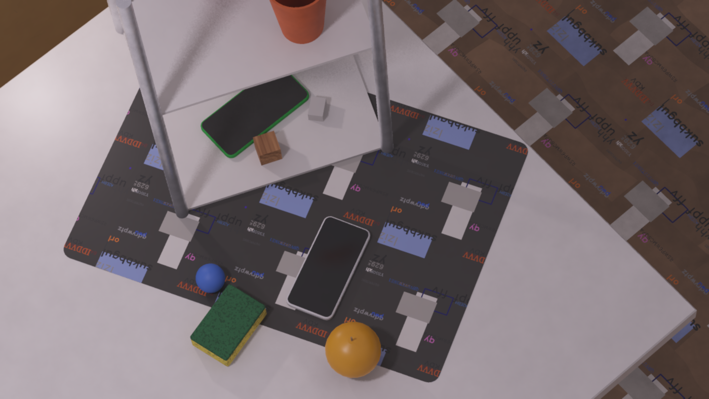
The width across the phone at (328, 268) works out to 0.07 metres.
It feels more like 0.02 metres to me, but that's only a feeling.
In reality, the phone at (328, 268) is 0.07 metres wide.
